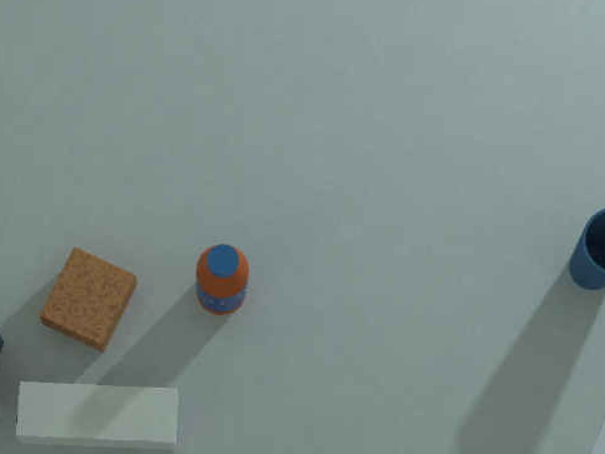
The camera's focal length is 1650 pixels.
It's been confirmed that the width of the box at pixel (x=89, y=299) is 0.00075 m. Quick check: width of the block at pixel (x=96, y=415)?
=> ~0.06 m
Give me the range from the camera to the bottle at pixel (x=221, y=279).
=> ~1.58 m
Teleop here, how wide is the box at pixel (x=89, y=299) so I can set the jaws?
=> Roughly 0.07 m. The 0.00075 m figure must have the wrong number or unit.
